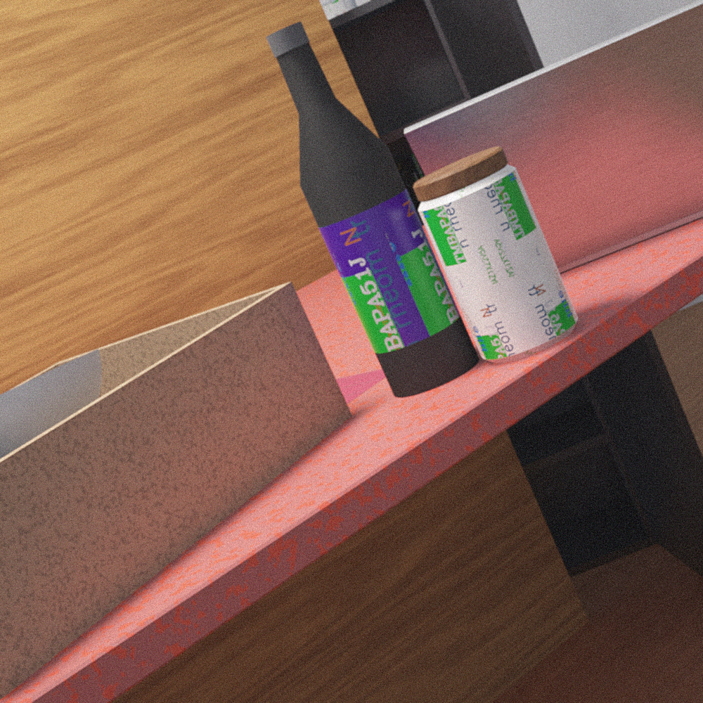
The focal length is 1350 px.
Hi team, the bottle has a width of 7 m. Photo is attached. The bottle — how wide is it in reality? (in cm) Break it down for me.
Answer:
7 m can't be right, so I'll go by the picture.
Distance from the camera ≈ 105.6 cm
Edges: (318, 226), (405, 188)
Span in the image = √((405 - 318)² + (226 - 188)²) = 95 px
Physical span = distance from the camera × span in the image / focal length = 105.6 × 95 / 1350 = 7.4 cm
